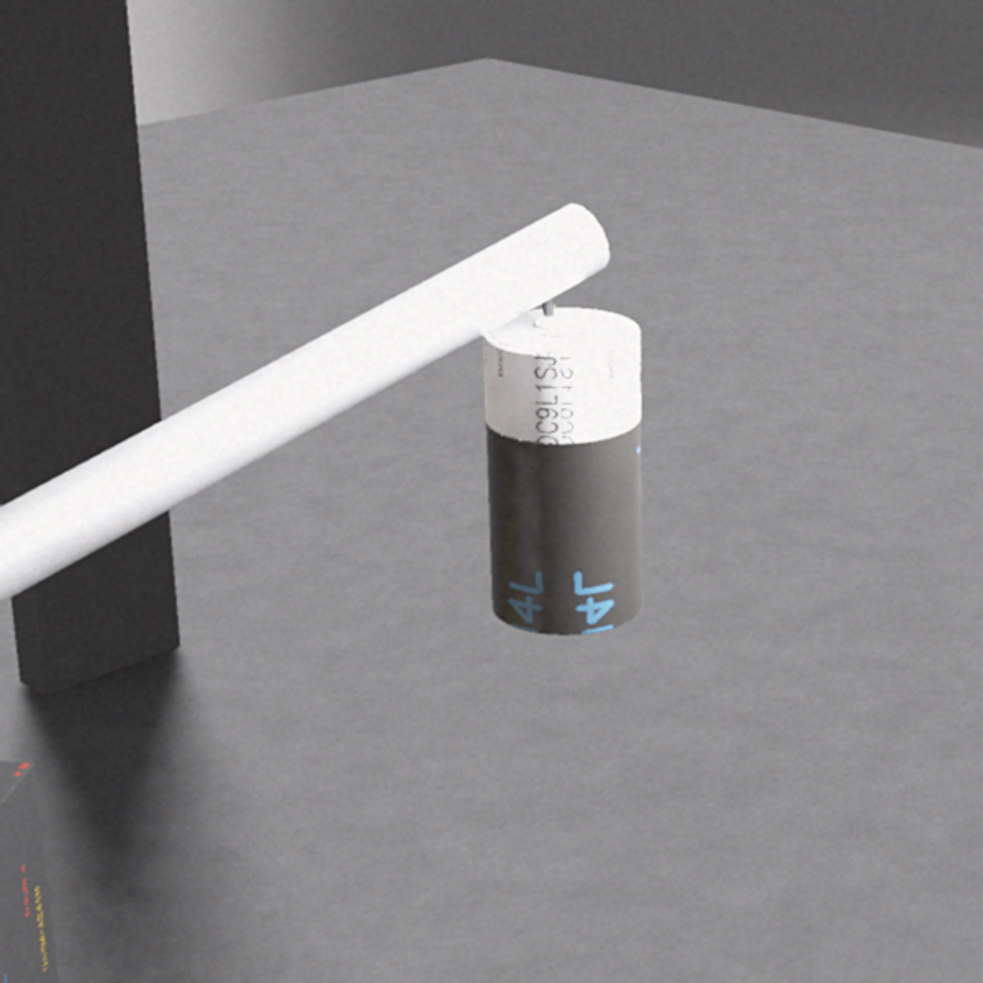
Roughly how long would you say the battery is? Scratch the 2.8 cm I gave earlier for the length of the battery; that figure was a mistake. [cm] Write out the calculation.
Depth ≈ 41.2 cm
Opposite edges: (561, 308), (564, 634)
Apparent span = √((564 − 561)² + (634 − 308)²) = 326 px
Focal length ≈ 2460 px
Physical span = depth × apparent span ÷ focal length = 41.2 × 326 ÷ 2460 = 5.5 cm
